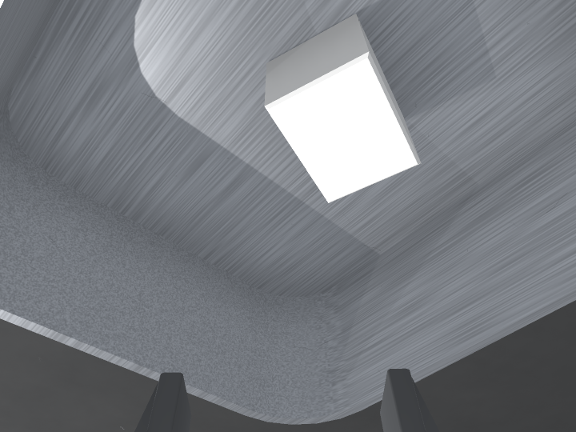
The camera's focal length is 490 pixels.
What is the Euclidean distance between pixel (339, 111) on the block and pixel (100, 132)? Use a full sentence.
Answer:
The segment joining pixel (339, 111) on the block and pixel (100, 132) has a length of 125 millimetres.
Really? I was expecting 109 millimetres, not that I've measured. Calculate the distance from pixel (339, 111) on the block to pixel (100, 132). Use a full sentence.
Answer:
The Euclidean distance from pixel (339, 111) on the block to pixel (100, 132) measures 125 millimetres.
